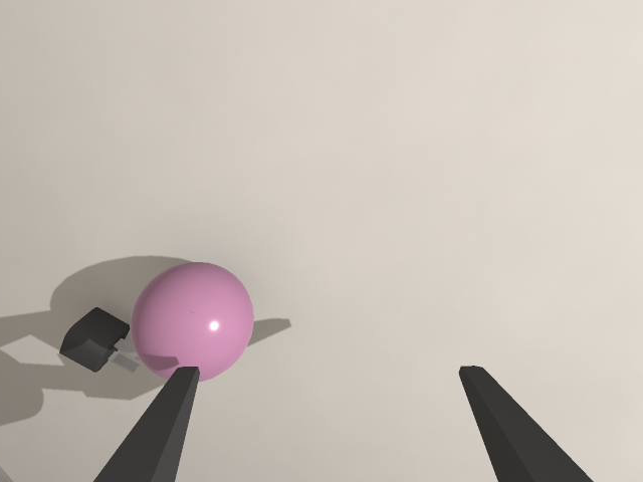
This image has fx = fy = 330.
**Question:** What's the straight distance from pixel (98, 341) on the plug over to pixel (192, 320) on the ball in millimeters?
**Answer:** 89mm

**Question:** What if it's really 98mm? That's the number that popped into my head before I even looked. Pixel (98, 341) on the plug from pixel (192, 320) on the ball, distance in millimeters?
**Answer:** 89mm

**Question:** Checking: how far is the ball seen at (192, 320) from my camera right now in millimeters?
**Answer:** 129mm

